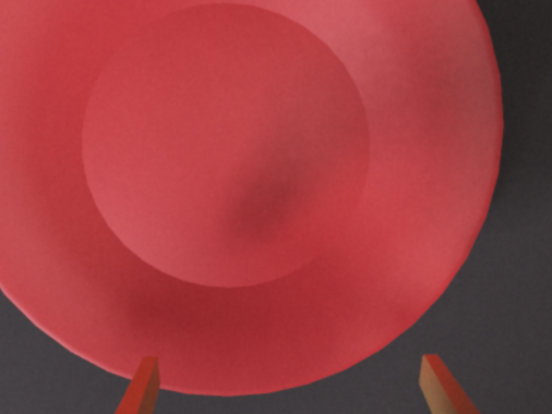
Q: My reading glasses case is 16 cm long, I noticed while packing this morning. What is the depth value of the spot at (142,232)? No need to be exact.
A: ~19 cm
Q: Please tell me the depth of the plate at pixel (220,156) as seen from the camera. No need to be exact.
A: ~18 cm
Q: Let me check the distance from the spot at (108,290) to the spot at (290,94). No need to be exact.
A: ~11 cm
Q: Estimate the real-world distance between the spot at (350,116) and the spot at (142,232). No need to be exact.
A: ~9 cm
